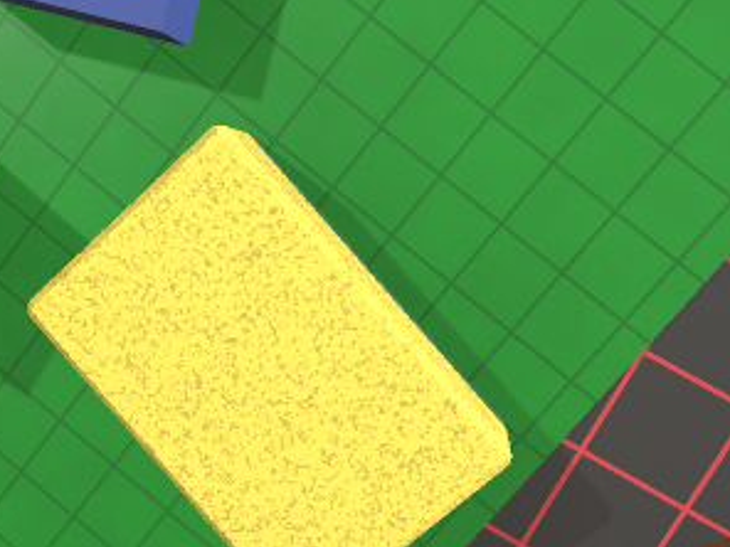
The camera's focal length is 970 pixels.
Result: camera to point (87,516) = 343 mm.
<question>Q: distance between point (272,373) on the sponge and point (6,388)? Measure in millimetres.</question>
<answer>115 mm</answer>
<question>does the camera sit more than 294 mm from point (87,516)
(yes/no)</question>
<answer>yes</answer>
